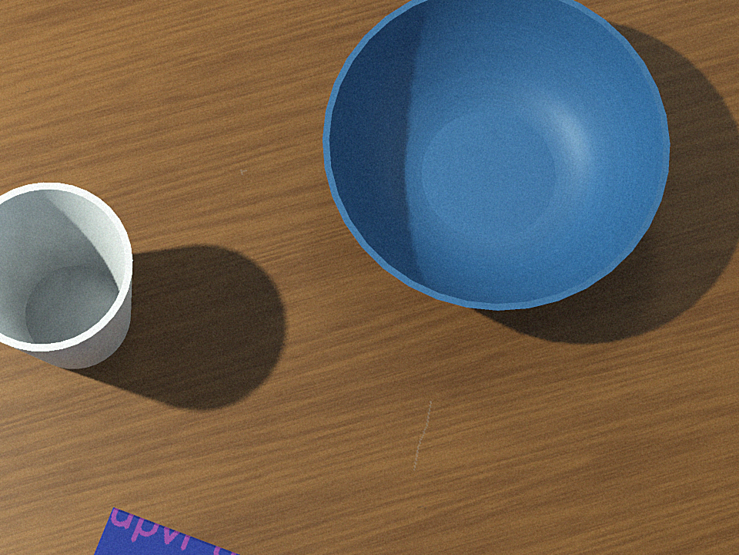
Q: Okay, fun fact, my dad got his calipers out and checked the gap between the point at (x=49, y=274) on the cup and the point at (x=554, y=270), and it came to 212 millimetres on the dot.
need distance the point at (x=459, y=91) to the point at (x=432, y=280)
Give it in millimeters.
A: 93 millimetres.
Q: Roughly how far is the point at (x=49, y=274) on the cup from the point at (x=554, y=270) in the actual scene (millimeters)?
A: 212 millimetres.
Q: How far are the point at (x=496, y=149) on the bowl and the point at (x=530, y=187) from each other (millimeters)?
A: 23 millimetres.
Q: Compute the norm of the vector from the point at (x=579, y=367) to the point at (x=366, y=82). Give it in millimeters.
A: 149 millimetres.
